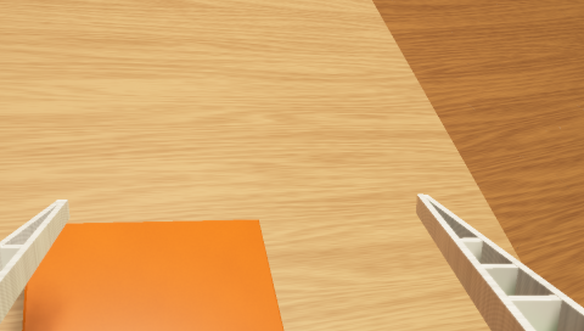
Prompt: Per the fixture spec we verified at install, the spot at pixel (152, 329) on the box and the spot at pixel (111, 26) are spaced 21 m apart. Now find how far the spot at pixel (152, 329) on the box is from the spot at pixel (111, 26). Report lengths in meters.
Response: I think there's been a mix-up: it looks like 0.214 m, not 21 m.

